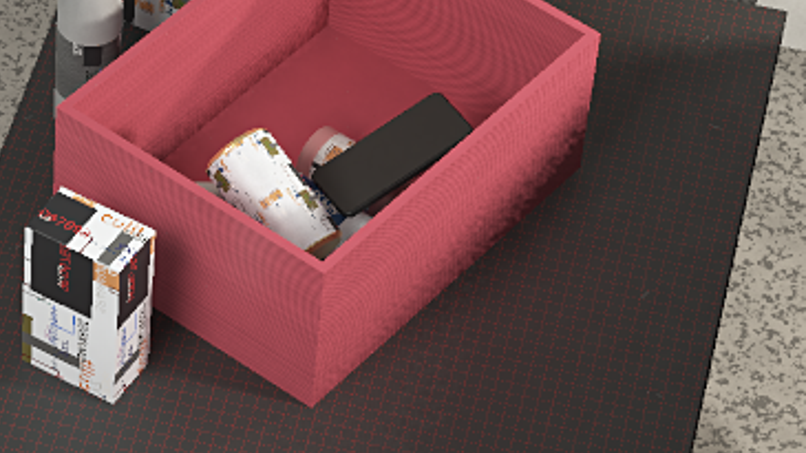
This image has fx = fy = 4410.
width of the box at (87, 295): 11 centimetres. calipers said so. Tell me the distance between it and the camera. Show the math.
Real size = 11.0 cm (given)
Endpoints: (26, 291), (151, 298)
Size in the image = √((151 - 26)² + (298 - 291)²) = 125 px
Distance = focal length · real size / size in the image = 4410 · 11.0 / 125 = 388.1 cm
